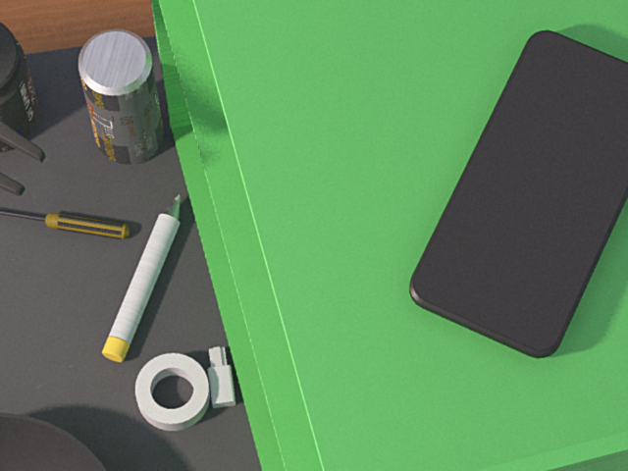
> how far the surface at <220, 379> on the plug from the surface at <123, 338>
approximately 78 mm
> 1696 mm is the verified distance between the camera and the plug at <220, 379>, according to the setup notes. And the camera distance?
1696 mm
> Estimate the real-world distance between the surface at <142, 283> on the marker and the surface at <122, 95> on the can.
approximately 166 mm
